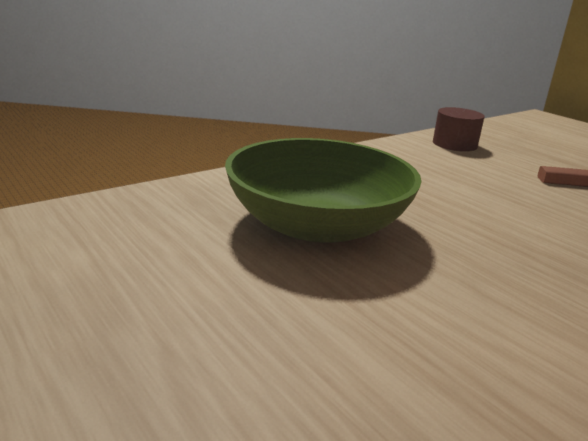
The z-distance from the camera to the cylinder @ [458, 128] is 39.2 cm.
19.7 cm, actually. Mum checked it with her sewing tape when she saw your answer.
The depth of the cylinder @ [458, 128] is 19.7 cm.
